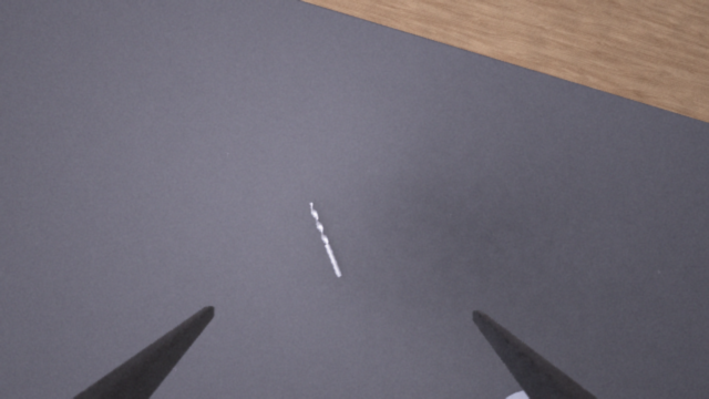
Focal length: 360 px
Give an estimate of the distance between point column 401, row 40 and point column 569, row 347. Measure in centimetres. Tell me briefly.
34.7 centimeters
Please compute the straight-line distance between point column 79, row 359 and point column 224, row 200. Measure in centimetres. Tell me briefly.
Around 21.5 centimeters.
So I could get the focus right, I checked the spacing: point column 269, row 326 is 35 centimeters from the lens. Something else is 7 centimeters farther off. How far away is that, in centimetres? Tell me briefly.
That would be 42 centimeters.
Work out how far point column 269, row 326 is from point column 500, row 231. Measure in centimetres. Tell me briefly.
I get 24.4 centimeters.
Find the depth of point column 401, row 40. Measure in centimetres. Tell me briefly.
The camera is 32.7 centimeters from point column 401, row 40.
